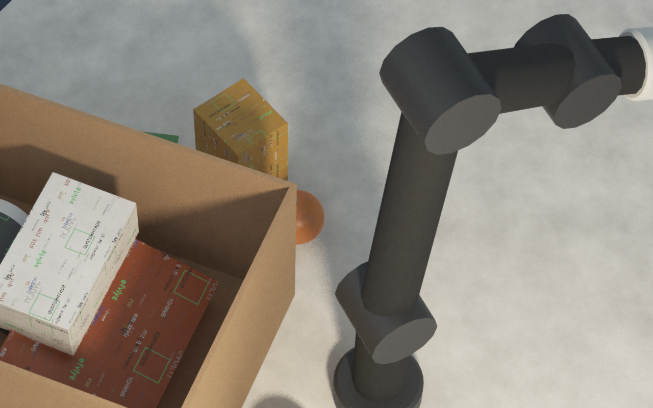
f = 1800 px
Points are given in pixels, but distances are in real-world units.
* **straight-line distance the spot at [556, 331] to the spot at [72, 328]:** 0.54 m
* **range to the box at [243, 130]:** 1.97 m
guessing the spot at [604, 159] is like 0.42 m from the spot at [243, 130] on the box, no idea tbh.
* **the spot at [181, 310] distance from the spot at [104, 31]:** 0.45 m
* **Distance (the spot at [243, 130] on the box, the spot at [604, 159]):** 0.44 m
